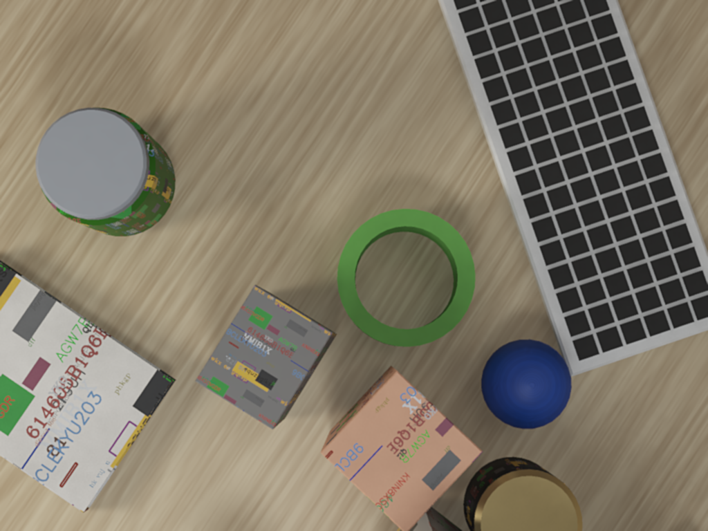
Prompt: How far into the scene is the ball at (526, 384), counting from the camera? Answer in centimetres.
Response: Approximately 94 cm.

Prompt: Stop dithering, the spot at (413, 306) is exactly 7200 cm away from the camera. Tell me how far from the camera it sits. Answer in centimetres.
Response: 7200 cm can't be right. It looks like about 101.1 cm.

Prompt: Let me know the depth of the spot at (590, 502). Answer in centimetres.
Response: Approximately 100.1 cm.

